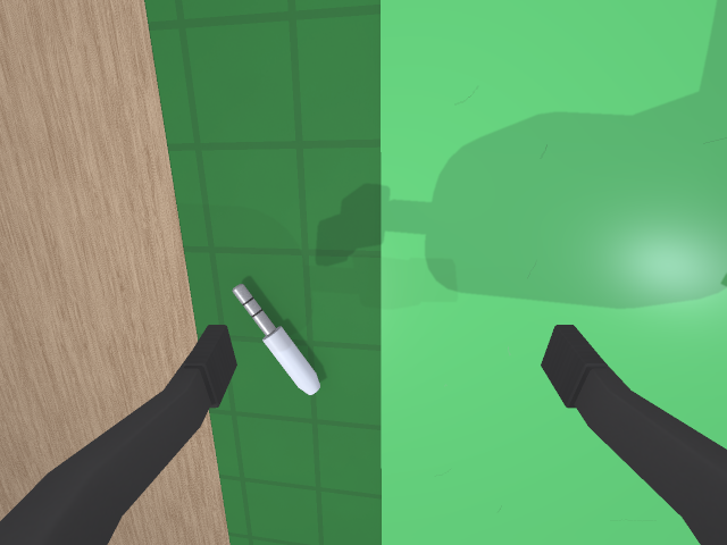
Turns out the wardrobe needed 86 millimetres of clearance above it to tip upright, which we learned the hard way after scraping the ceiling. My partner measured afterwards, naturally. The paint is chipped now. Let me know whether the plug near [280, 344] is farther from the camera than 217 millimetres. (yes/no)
No
